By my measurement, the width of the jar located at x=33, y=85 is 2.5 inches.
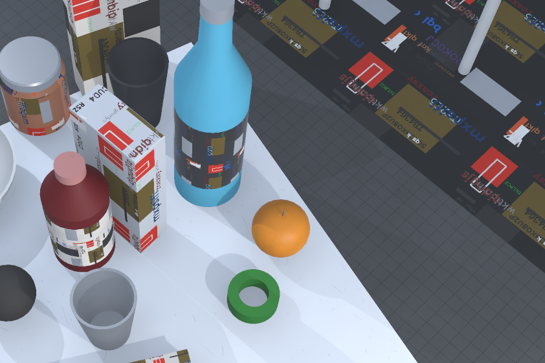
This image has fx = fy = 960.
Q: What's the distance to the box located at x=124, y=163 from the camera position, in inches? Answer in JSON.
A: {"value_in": 31}
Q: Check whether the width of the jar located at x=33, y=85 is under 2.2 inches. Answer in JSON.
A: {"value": false}
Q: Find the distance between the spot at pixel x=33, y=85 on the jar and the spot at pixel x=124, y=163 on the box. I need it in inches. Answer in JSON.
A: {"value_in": 6.7}
